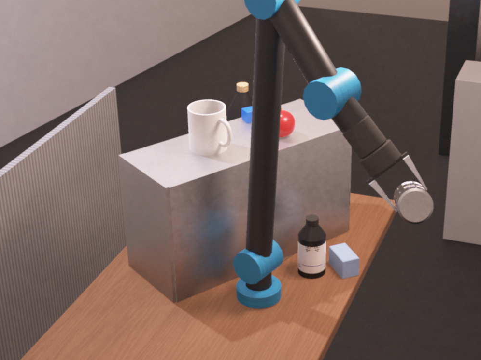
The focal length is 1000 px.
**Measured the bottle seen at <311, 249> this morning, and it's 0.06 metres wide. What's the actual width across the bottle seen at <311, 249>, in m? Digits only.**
0.06

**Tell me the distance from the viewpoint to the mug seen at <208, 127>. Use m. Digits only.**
2.1

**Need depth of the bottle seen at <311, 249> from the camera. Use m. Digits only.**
2.17

